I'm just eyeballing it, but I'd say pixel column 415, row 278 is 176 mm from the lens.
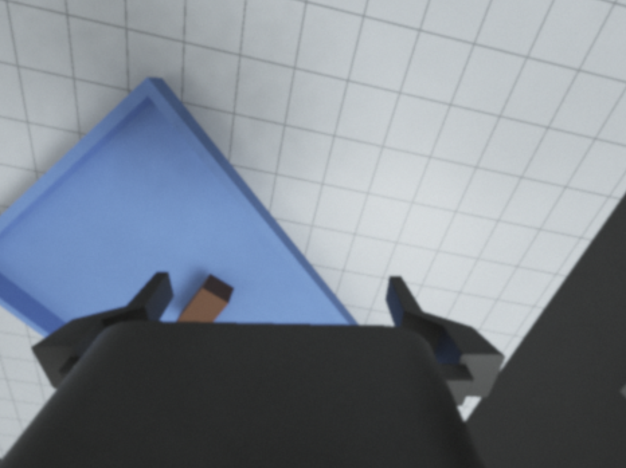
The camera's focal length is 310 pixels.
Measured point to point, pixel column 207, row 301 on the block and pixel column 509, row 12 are 273 mm apart.
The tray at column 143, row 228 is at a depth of 237 mm.
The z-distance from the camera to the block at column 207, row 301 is 242 mm.
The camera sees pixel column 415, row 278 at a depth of 264 mm.
